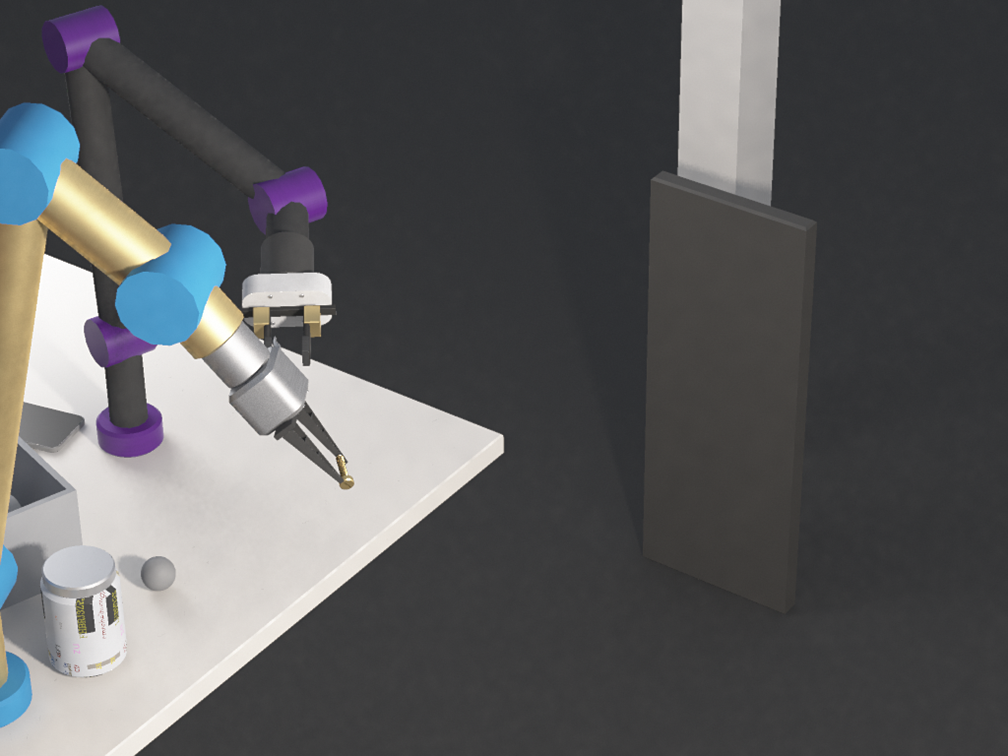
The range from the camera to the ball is 3.28m.
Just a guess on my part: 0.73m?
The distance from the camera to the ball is 3.28m.
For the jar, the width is 0.09m.
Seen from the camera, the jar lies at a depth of 3.12m.
